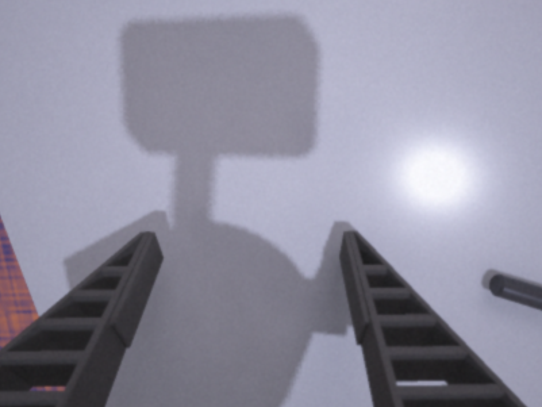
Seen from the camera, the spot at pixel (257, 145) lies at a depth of 10.7 cm.
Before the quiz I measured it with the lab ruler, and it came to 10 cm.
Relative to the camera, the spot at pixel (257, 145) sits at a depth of 10 cm.
